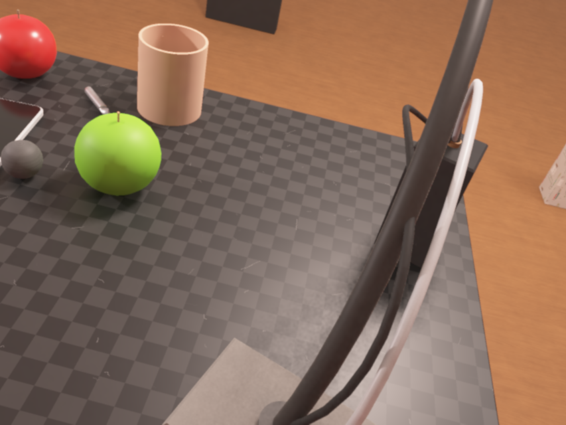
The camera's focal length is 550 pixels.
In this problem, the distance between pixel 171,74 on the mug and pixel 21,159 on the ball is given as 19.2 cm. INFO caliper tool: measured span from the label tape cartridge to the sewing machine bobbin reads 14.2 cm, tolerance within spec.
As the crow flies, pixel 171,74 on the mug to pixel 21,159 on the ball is 19.2 cm.
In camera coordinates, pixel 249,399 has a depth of 31.8 cm.
